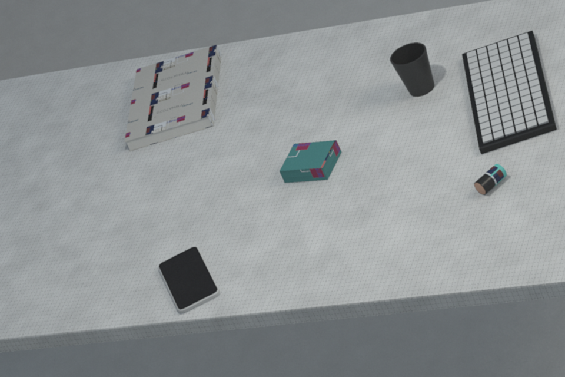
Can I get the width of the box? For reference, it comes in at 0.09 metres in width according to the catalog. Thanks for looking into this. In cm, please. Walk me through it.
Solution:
Real span = 9.0 cm (your figure)
So the width is 9.0 cm.
